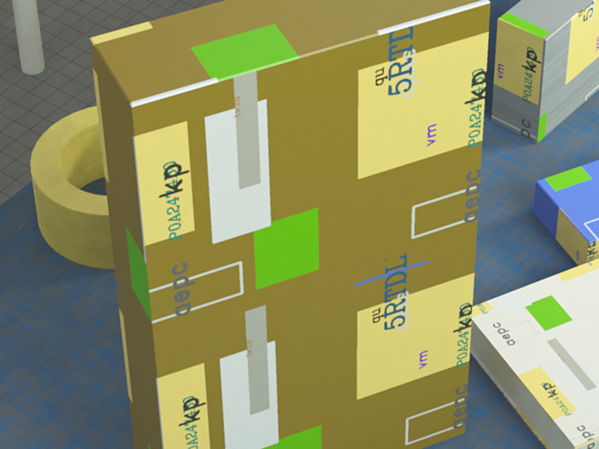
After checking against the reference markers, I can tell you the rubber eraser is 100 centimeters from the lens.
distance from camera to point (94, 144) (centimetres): 136.2
